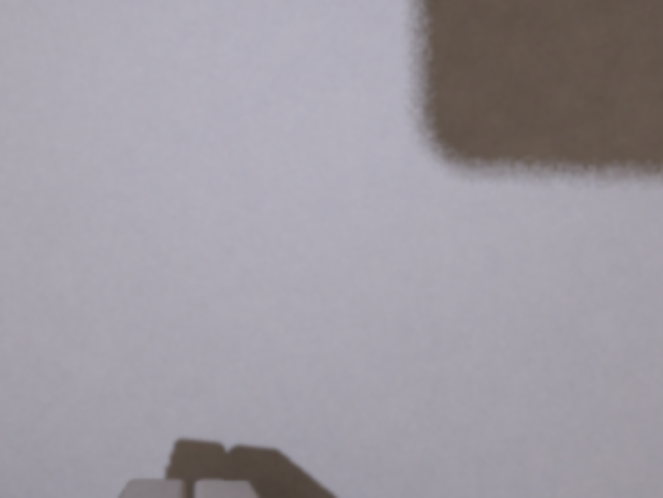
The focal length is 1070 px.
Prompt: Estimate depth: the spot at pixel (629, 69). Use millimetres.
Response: 118 mm

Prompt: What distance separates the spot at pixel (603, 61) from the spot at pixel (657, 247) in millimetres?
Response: 21 mm

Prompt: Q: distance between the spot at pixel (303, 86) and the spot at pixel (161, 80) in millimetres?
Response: 17 mm

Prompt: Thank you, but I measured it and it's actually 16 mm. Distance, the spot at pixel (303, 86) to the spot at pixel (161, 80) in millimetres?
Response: 16 mm

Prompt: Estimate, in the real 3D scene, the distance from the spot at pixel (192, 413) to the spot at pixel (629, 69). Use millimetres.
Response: 61 mm

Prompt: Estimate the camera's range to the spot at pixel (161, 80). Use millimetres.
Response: 117 mm

